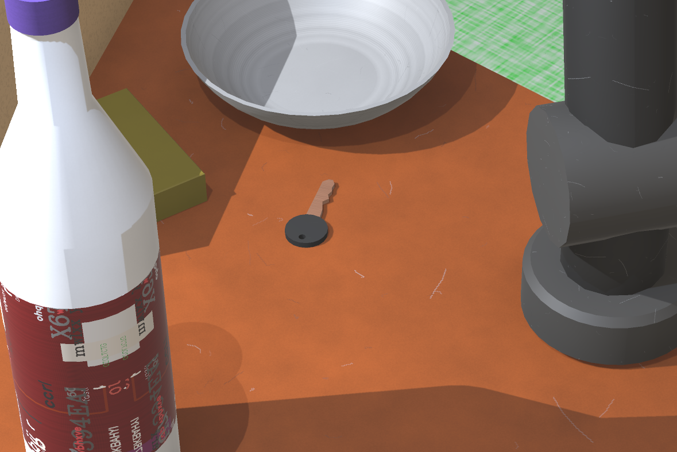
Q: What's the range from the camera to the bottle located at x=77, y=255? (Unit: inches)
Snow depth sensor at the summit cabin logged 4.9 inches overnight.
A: 36.5 inches
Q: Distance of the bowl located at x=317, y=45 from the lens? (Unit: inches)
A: 52.3 inches
